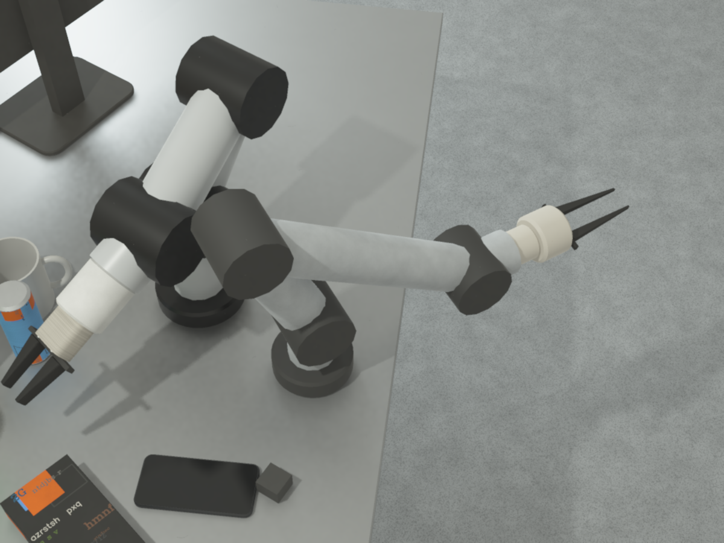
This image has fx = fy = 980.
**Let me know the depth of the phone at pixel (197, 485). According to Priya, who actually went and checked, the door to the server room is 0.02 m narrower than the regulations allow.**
Somewhere near 1.28 m.

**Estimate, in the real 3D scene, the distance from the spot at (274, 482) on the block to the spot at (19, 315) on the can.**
Around 0.41 m.

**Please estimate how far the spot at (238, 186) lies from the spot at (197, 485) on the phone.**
My estimate is 0.55 m.

